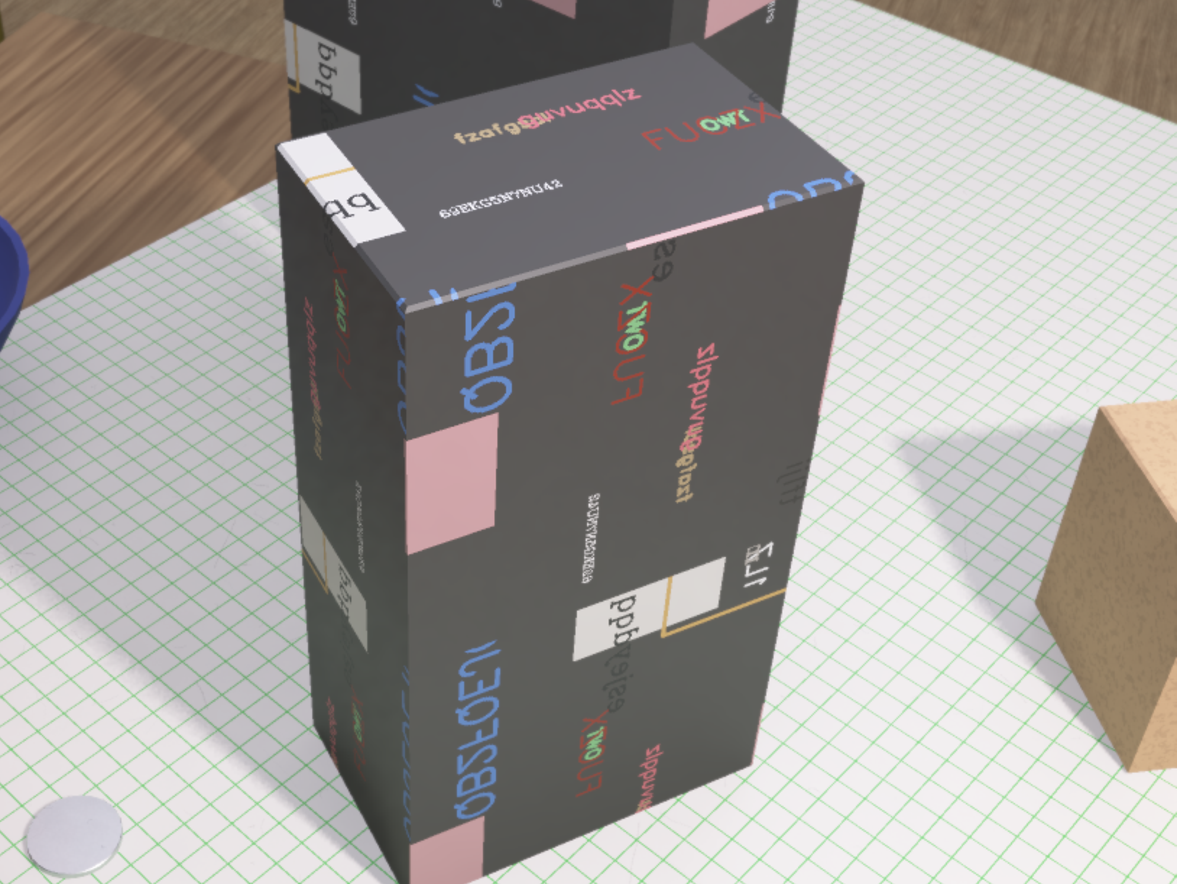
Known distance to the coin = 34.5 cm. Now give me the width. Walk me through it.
Distance: about 34.5 cm (your figure)
Edge pixels: (28, 836), (122, 836)
Apparent span = 122 - 28 = 94 px
Focal length: about 1710 px
Real span = distance * apparent span / focal length = 34.5 * 94 / 1710 = 1.9 cm
